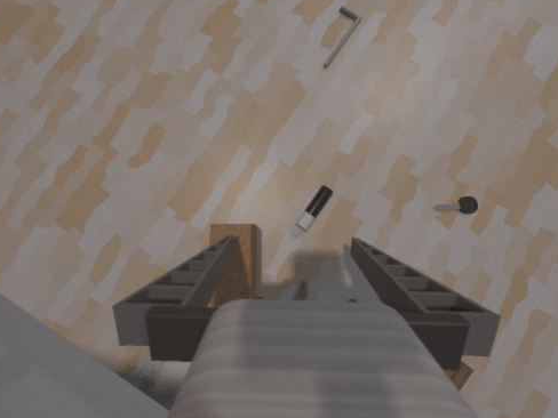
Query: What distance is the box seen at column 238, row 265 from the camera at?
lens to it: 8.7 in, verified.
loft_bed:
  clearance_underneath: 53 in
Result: 8.7 in
